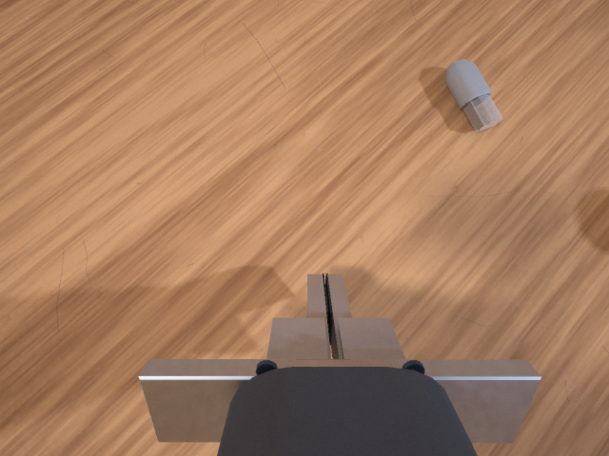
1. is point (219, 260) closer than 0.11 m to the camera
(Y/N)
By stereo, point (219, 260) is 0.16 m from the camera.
N
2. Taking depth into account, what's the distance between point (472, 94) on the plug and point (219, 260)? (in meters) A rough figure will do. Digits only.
0.17
